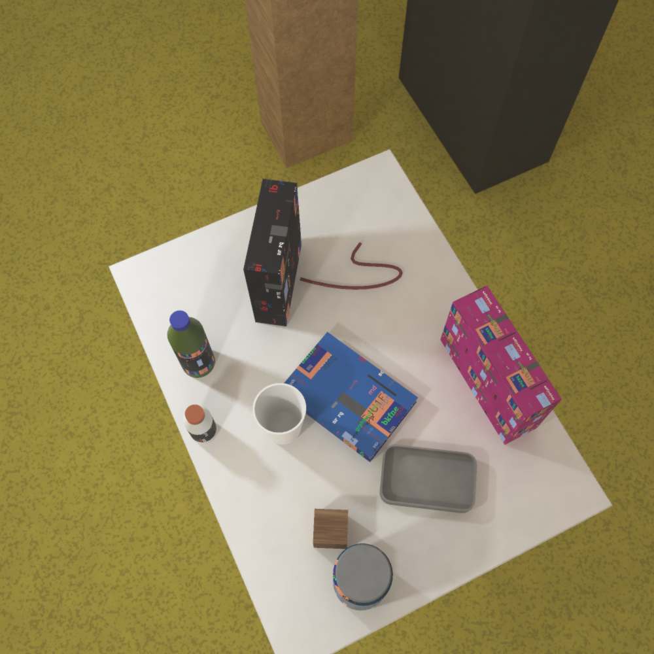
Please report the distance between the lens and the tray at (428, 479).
131.3 cm
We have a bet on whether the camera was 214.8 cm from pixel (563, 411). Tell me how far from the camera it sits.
231.5 cm
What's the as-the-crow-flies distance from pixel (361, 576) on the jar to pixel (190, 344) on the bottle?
44.1 cm
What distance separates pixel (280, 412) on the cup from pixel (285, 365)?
8.6 cm
